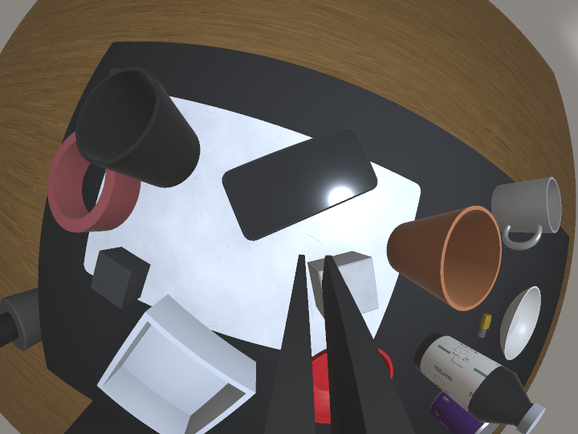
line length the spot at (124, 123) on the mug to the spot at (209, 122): 3 inches
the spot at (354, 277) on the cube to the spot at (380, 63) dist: 64 inches
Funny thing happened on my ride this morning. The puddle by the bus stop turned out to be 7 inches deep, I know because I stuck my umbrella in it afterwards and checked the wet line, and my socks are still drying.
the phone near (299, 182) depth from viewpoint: 8 inches
